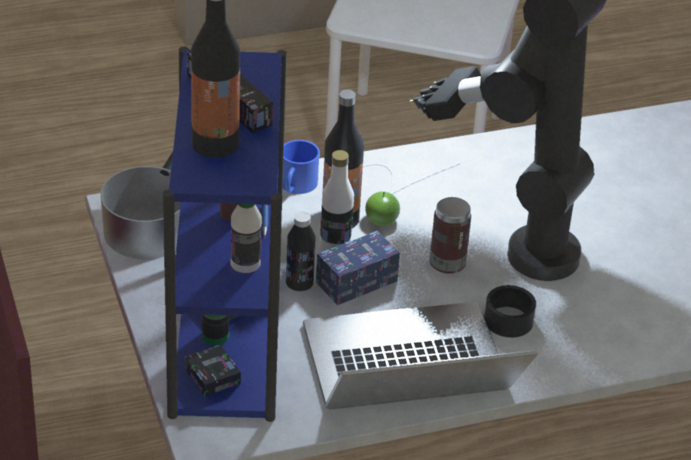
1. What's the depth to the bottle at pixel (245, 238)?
3.09 m
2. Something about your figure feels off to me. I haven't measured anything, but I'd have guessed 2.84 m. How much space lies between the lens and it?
3.09 m
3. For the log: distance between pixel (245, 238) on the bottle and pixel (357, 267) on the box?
0.4 m
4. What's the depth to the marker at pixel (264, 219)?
3.24 m
